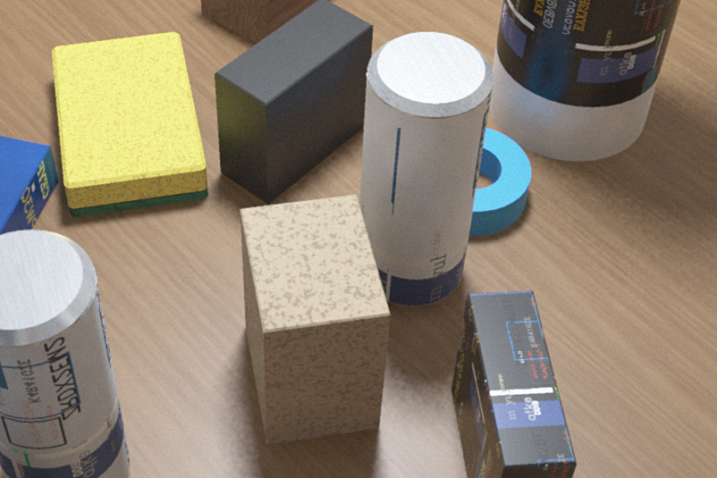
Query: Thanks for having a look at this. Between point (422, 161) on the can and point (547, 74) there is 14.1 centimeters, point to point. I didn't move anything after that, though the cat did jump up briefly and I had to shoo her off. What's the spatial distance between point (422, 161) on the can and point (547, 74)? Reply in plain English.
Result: 14.1 centimeters
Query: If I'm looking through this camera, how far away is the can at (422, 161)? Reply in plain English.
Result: Depth: 51.7 centimeters.
